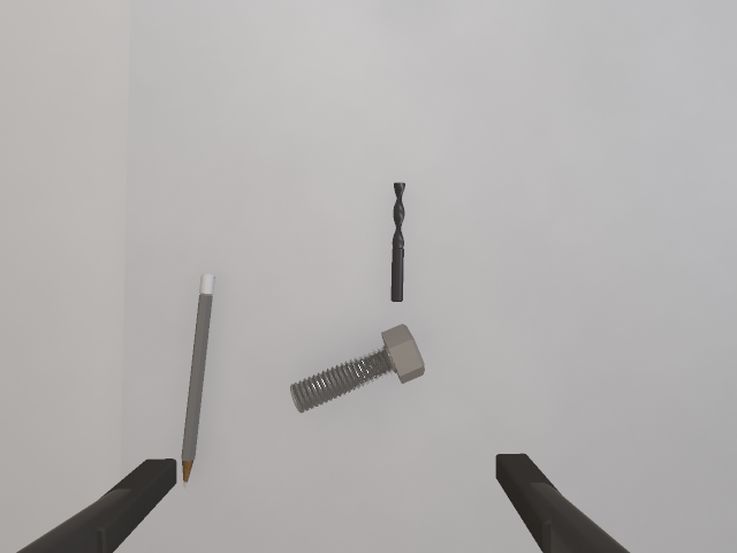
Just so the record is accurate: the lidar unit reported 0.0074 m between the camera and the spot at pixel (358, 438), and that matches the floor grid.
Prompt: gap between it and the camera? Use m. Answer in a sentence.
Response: 0.0074 m can't be right. It looks like about 0.216 m.

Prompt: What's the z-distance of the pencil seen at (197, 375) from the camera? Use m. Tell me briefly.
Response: Maybe 0.207 m.

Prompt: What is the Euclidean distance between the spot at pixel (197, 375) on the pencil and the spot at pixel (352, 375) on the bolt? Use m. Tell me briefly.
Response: About 0.082 m.

